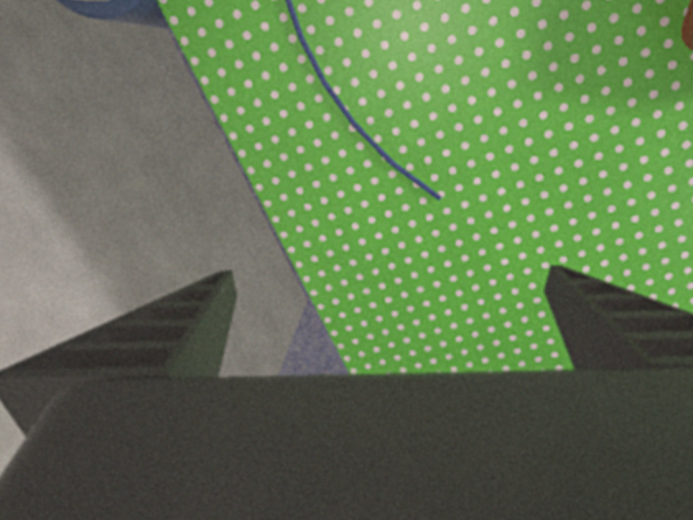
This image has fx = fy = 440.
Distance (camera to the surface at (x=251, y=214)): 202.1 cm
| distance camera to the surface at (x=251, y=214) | 202.1 cm |
